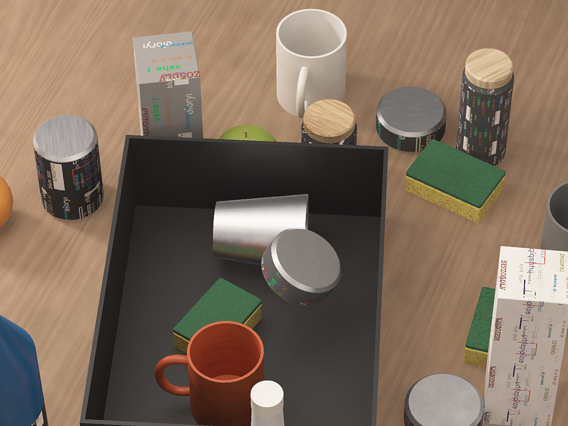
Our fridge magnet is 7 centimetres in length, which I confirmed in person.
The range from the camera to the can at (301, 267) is 219 centimetres.
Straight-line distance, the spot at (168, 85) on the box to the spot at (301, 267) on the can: 26 centimetres.
